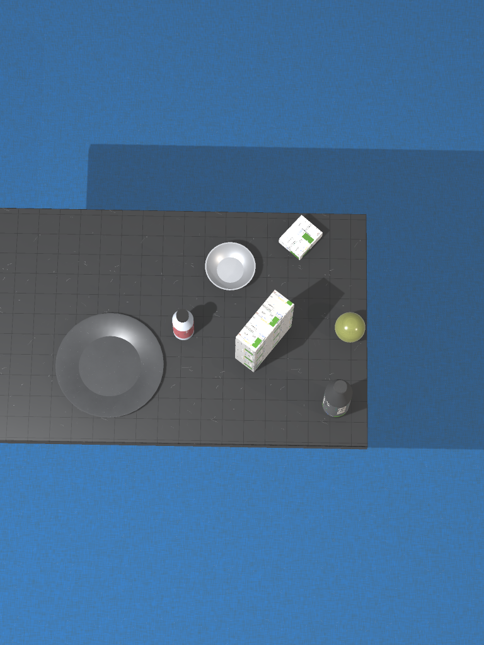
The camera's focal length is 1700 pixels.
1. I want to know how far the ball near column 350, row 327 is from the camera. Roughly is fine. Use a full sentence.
Relative to the camera, the ball near column 350, row 327 sits at a depth of 13 ft.
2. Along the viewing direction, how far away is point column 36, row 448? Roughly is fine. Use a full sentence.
Point column 36, row 448 has a depth from the camera of 16 ft.
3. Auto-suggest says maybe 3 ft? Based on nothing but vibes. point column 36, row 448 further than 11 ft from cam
yes
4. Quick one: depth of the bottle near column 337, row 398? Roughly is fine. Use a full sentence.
The distance between the lens and the bottle near column 337, row 398 is 13 ft.
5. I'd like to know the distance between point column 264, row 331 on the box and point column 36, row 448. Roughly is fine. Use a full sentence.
The 3D distance between point column 264, row 331 on the box and point column 36, row 448 comes to 4 ft.
